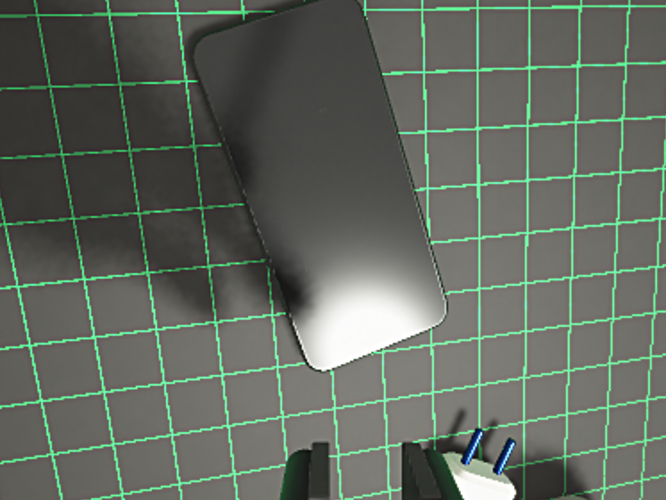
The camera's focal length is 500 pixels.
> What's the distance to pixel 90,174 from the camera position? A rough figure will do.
19cm
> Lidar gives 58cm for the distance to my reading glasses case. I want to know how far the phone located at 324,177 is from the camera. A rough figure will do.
21cm
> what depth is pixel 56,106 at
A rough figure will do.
19cm
